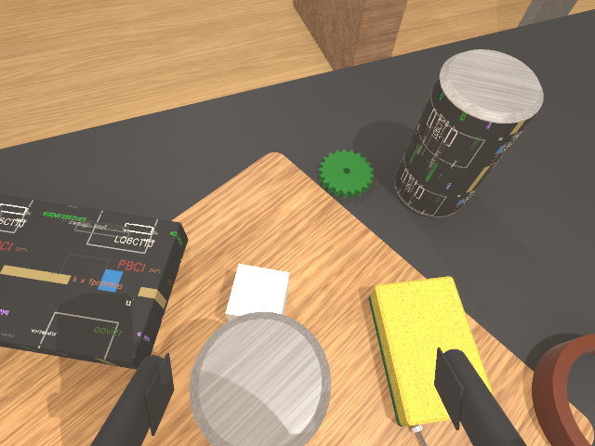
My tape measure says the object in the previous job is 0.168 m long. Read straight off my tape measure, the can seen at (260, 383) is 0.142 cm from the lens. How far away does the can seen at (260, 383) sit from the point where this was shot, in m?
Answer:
That 0.142 cm doesn't fit this picture. I'd estimate 0.142 m.
